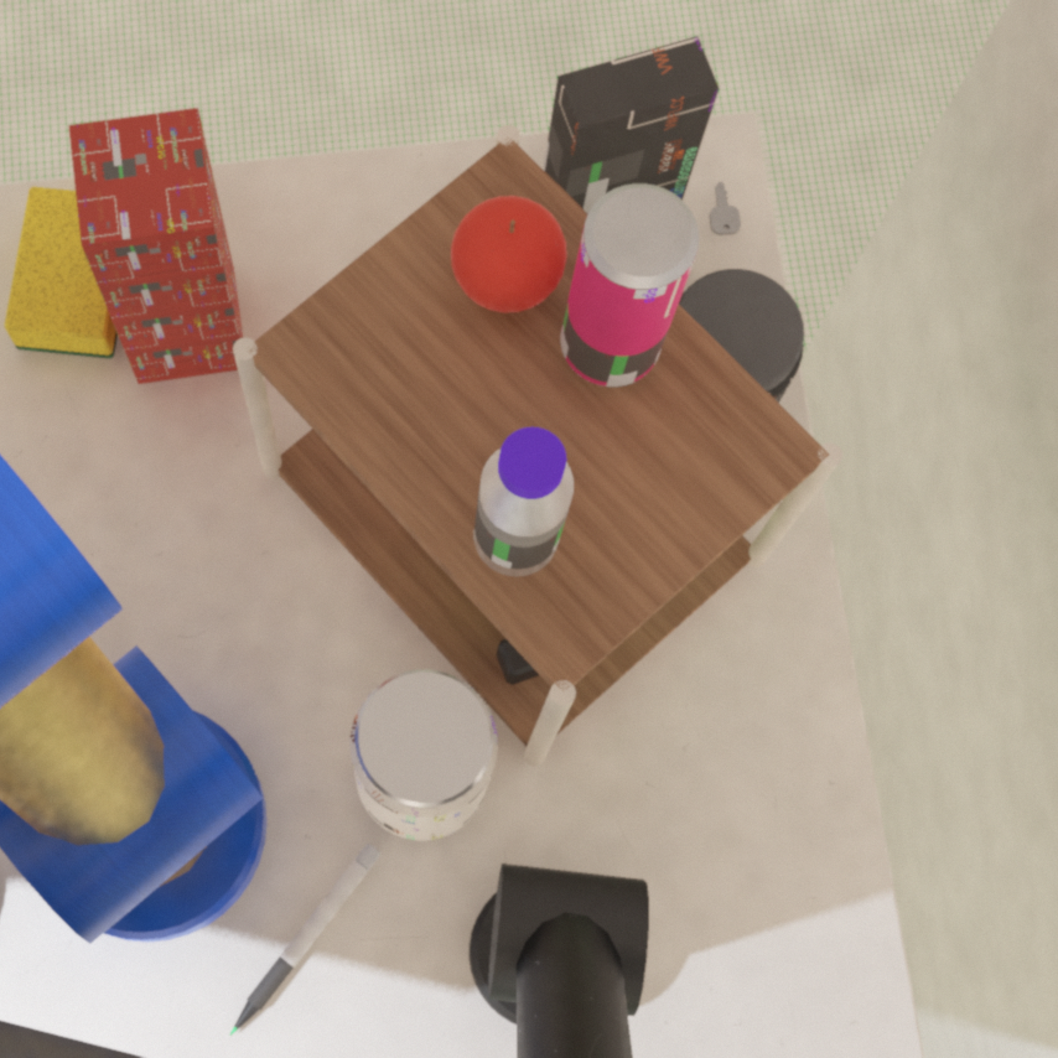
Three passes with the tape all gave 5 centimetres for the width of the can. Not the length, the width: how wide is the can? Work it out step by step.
Actual size ≈ 5.0 cm (as stated)
There's nothing to calculate: the width is 5.0 cm.
